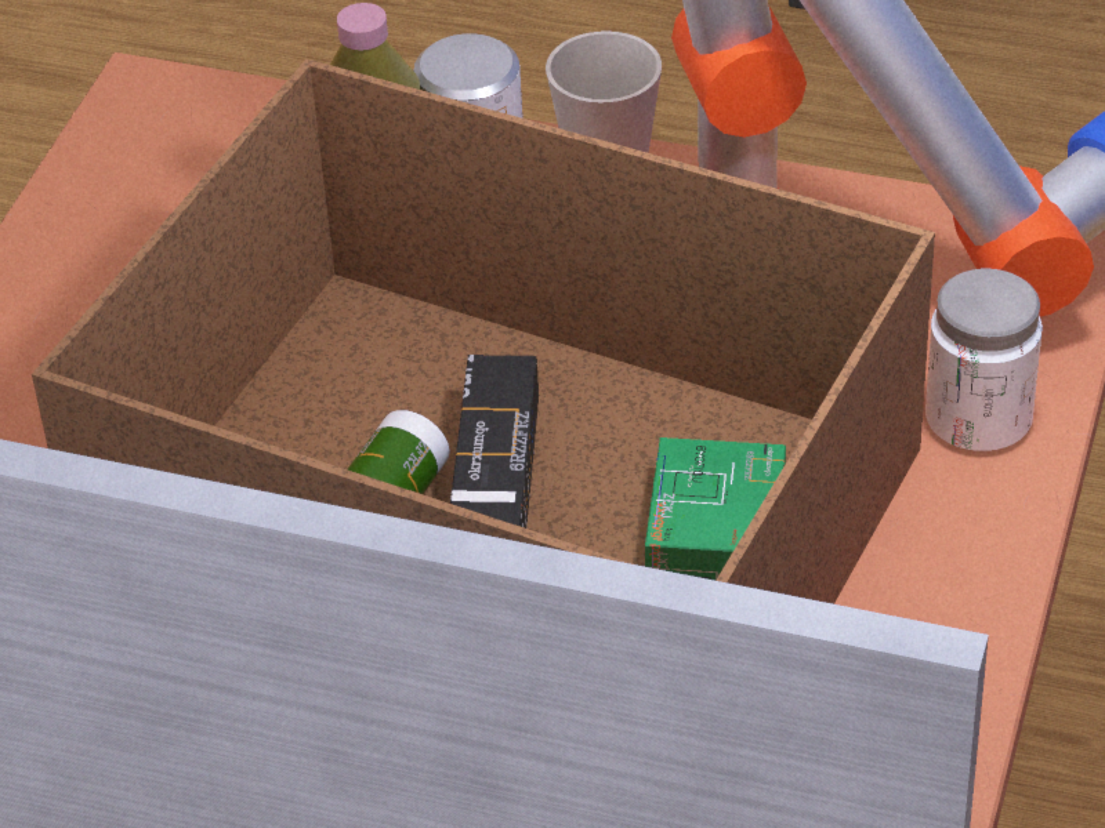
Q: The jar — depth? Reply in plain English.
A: Maybe 5.6 feet.
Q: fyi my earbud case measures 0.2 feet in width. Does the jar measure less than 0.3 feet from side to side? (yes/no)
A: Yes.
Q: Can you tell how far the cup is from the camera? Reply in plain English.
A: 6.4 feet, roughly.
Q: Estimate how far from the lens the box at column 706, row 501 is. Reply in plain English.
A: About 5.6 feet.
